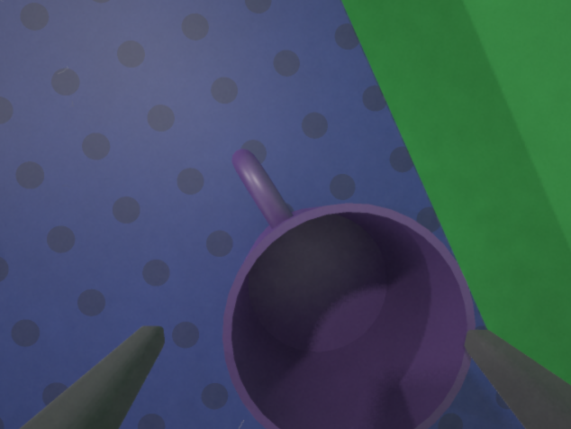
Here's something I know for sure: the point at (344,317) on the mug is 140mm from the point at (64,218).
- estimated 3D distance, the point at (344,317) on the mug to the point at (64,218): 140mm
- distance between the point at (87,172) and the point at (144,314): 72mm
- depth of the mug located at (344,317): 142mm
